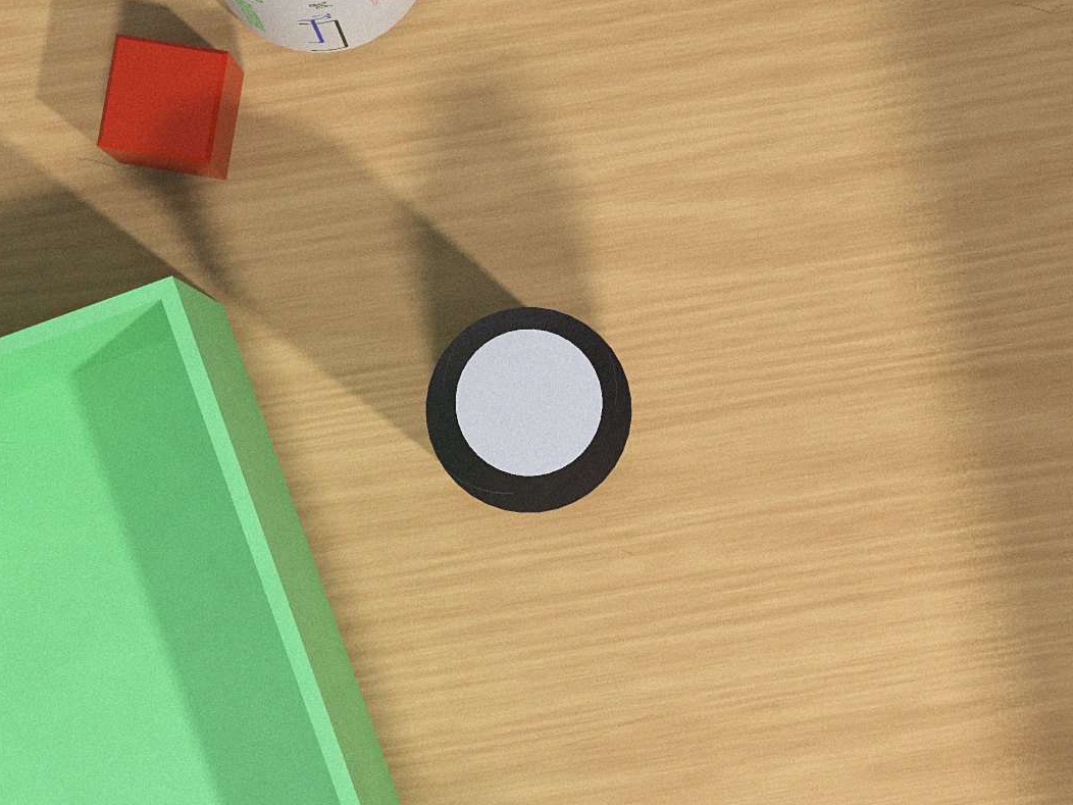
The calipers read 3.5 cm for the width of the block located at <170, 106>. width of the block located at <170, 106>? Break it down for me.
Physical size ≈ 3.5 cm (as stated)
So the width is 3.5 cm.
